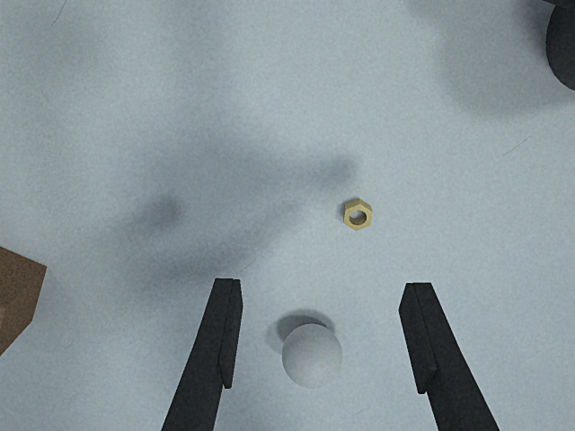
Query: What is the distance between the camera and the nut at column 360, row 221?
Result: The nut at column 360, row 221 sits about 23.3 centimeters away.
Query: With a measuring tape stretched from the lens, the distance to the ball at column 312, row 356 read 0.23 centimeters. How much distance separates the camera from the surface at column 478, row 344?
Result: Roughly 28.1 centimeters from the viewpoint.
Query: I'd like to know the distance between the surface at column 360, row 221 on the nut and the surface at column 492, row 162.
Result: That's roughly 8 centimeters.
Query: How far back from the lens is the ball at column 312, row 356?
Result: About 24.8 centimeters, going by the photo. Is 0.23 centimeters a typo?
